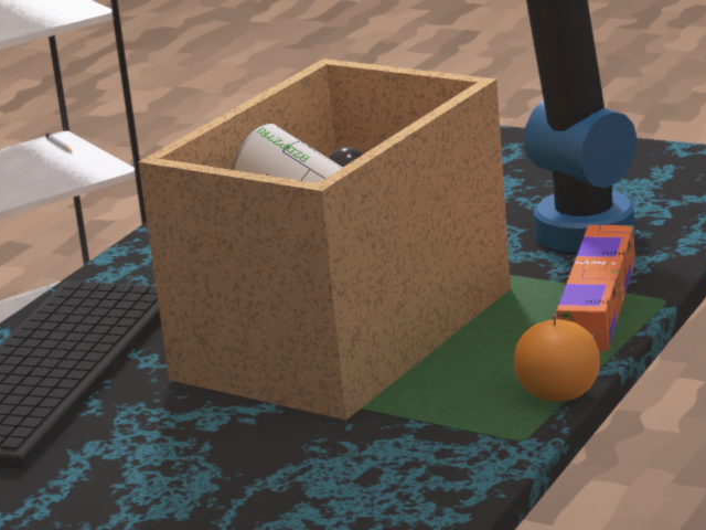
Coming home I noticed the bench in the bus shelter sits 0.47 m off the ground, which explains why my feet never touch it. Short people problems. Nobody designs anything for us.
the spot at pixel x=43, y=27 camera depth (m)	3.3
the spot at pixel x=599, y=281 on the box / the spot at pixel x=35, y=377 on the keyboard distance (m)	0.5
